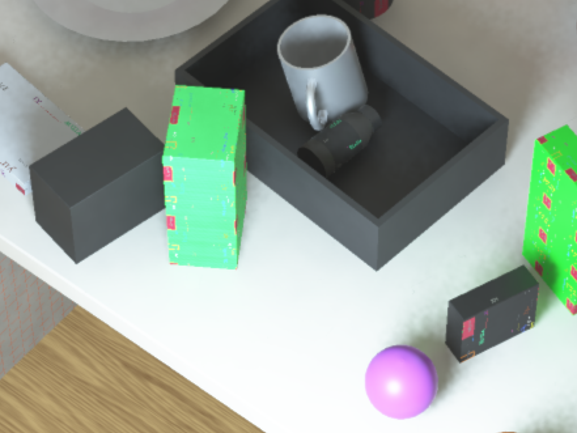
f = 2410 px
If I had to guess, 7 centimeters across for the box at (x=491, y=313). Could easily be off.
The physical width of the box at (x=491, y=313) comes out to 10 centimeters.
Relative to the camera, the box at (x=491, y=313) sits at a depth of 238 centimeters.
